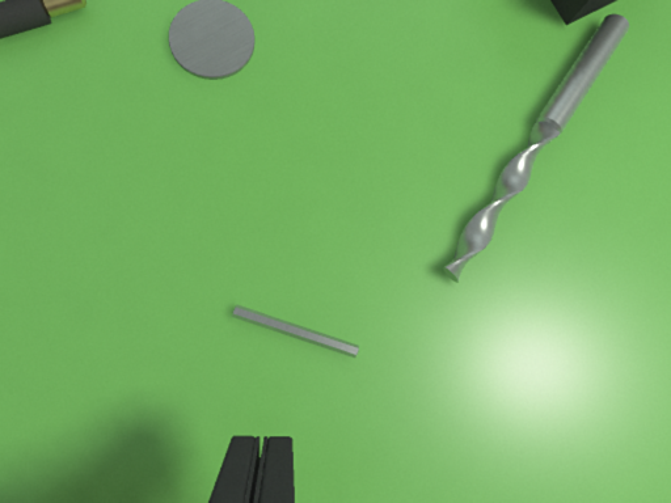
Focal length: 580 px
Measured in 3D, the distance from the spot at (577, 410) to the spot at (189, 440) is 10.5 centimetres.
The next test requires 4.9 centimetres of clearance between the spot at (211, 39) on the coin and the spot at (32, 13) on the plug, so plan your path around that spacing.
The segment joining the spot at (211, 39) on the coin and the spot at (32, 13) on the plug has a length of 4.7 centimetres.
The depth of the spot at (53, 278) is 15 centimetres.
